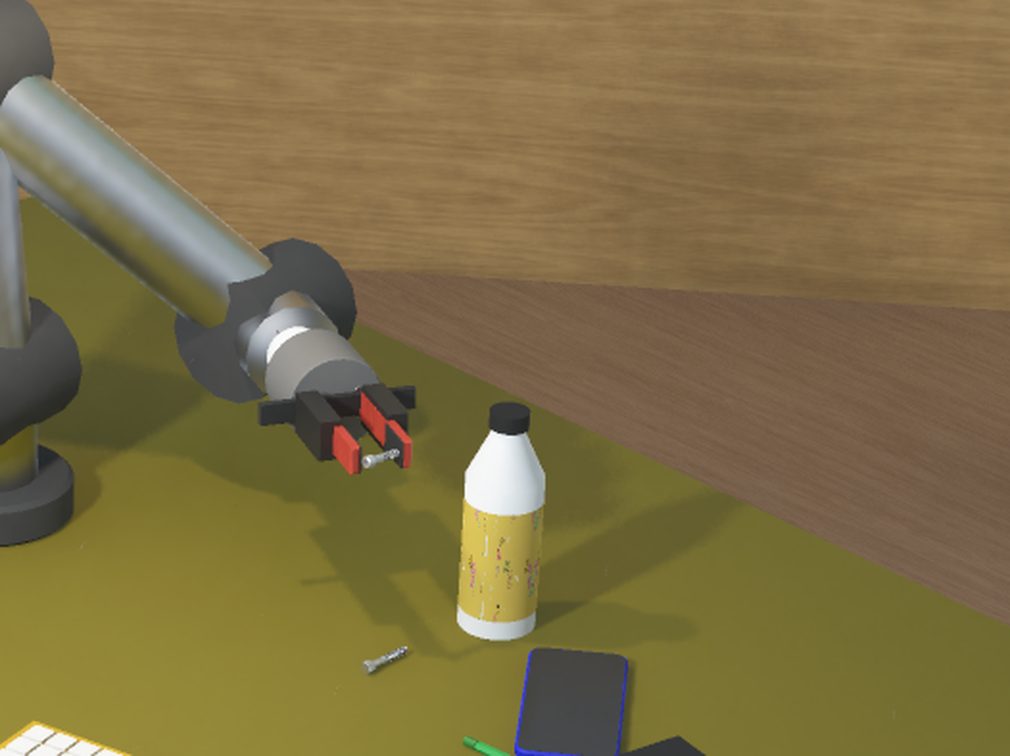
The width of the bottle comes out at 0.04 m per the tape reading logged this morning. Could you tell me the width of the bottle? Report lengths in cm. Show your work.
Real size = 4.0 cm (given)
No estimate is needed, so the answer is 4.0 cm.
